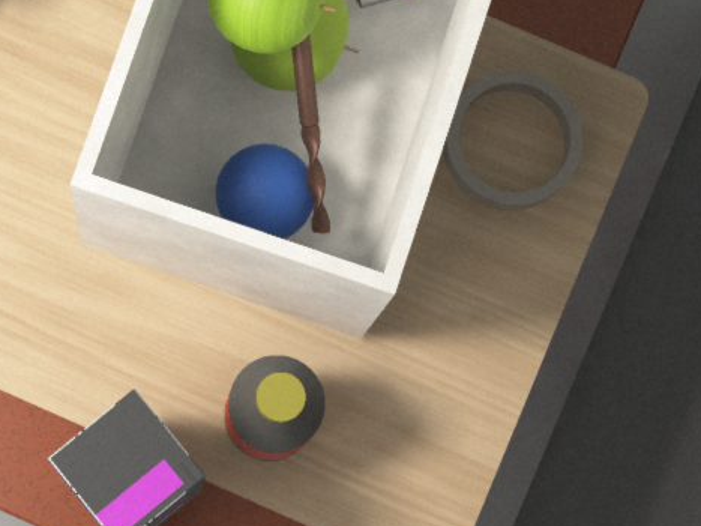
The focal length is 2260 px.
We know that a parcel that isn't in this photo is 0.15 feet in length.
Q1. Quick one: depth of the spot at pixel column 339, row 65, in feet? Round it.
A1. Seen from the camera, the spot at pixel column 339, row 65 lies at a depth of 5 feet.

